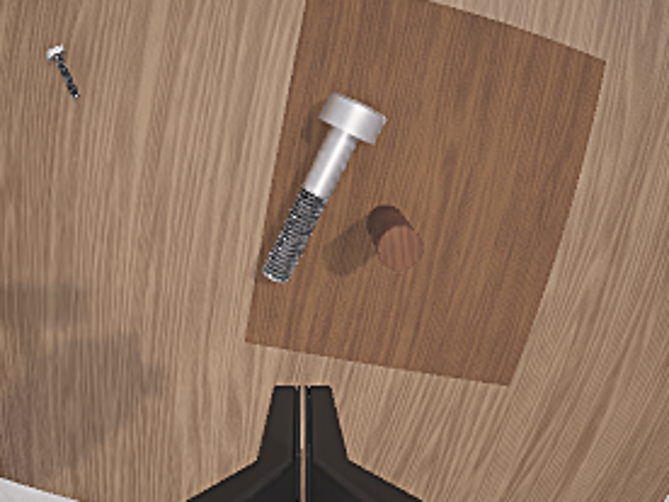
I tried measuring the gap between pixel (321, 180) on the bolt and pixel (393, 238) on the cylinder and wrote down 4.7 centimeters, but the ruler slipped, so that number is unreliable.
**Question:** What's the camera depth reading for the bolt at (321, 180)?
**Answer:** roughly 31.7 centimeters

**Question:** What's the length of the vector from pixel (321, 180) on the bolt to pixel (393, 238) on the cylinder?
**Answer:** roughly 6 centimeters

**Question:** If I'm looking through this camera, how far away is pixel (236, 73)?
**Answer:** roughly 32.4 centimeters

